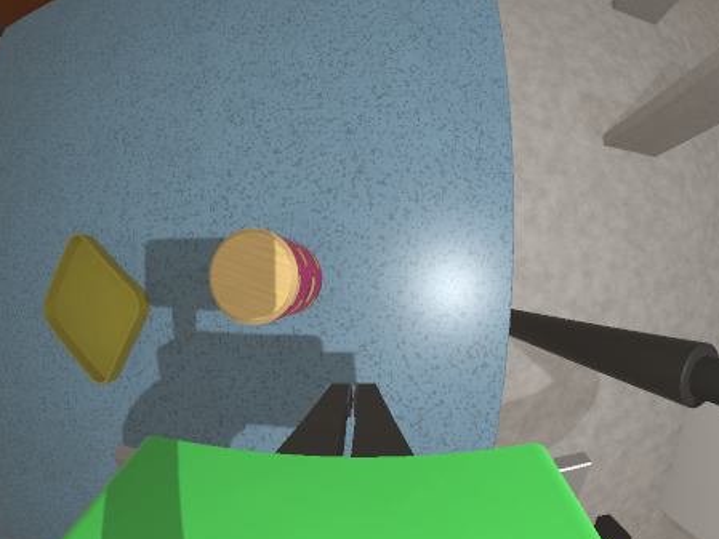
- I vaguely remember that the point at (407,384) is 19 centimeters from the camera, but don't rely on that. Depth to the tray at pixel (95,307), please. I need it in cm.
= 38.8
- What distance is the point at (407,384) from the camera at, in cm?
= 35.9
